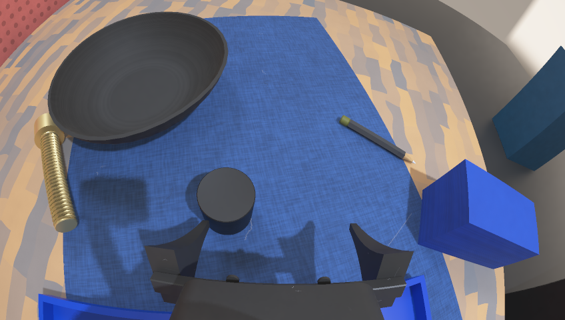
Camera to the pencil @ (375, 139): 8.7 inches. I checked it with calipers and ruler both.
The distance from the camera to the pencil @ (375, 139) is 8.7 inches.
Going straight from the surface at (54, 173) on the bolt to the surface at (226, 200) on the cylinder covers 5.5 inches.
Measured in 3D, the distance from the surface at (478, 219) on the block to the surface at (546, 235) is 87.9 inches.
